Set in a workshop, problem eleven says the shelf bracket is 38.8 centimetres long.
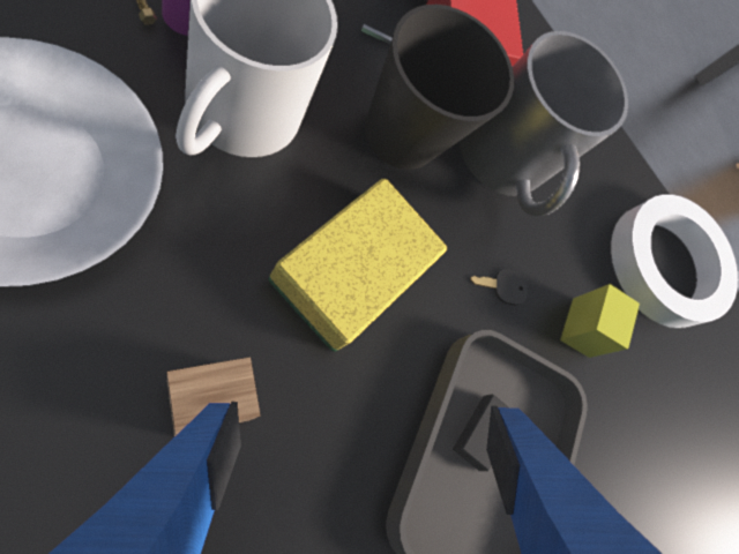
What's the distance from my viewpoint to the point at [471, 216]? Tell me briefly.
Approximately 42.8 centimetres.

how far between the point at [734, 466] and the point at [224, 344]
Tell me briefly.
Looks like 41 centimetres.

